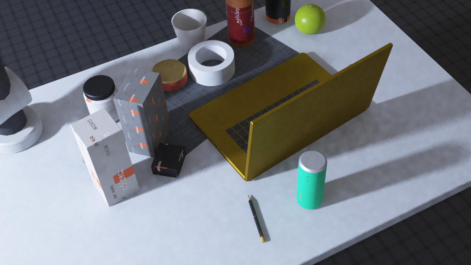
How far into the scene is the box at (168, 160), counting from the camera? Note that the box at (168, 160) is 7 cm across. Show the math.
Actual size ≈ 7.0 cm (your figure)
Endpoints: (154, 158), (183, 162)
Apparent size = √((183 − 154)² + (162 − 158)²) = 29 px
Focal length ≈ 590 px
Distance = focal length × actual size ÷ apparent size = 590 × 7.0 ÷ 29 = 142.4 cm
